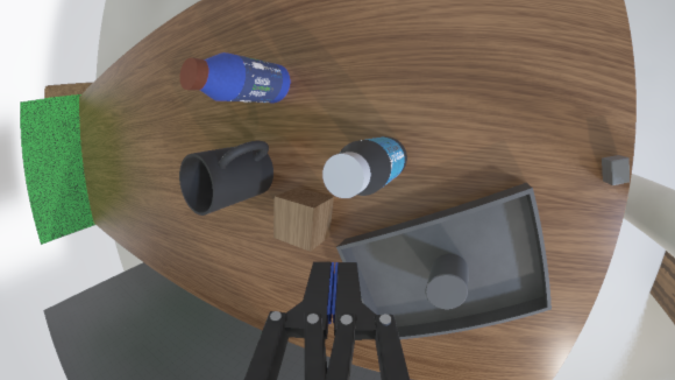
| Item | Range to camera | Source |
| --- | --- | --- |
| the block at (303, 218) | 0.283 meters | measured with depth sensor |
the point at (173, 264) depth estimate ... 0.543 meters
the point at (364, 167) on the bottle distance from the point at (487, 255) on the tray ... 0.176 meters
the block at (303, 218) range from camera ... 0.283 meters
